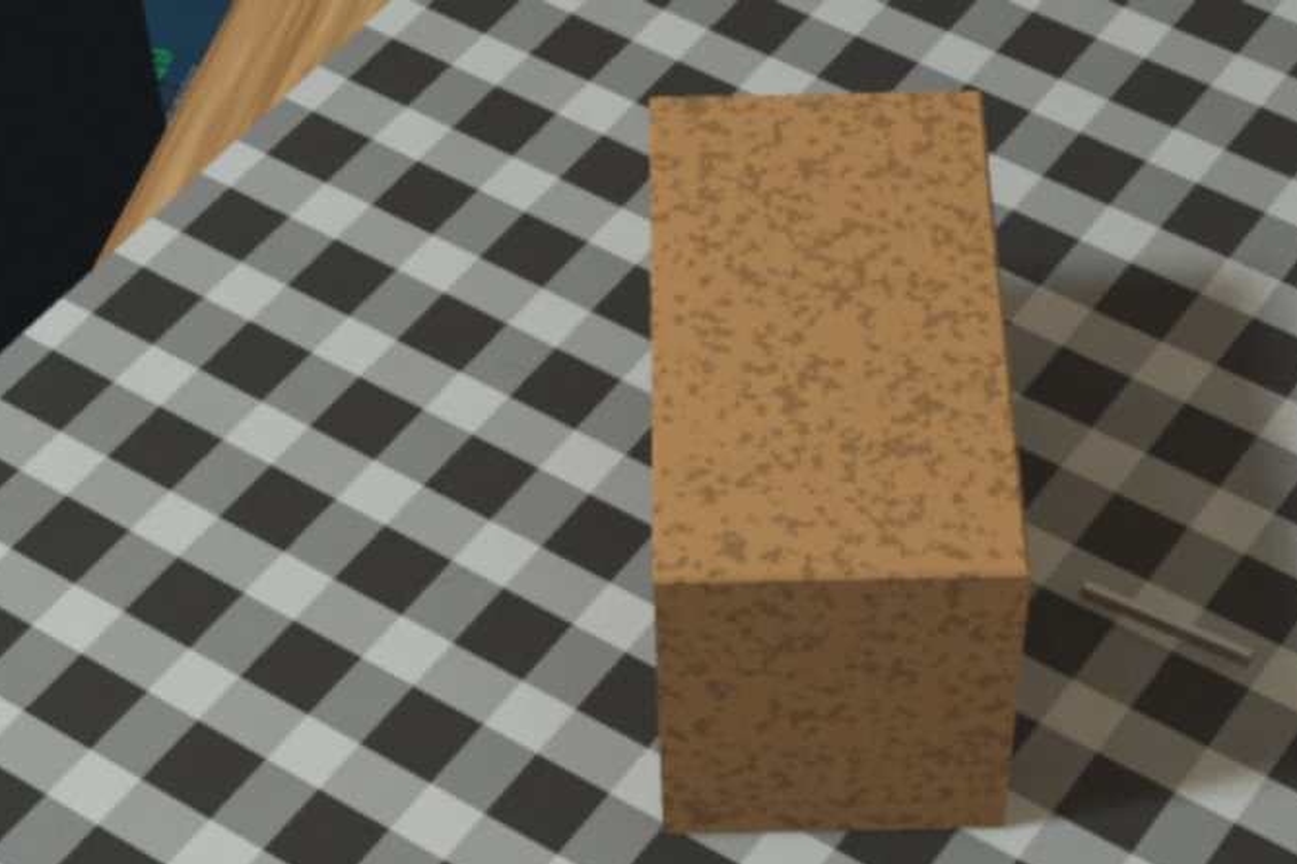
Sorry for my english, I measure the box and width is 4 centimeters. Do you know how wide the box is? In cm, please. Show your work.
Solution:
Physical span = 4.0 cm (given)
There's nothing to calculate: the width is 4.0 cm.
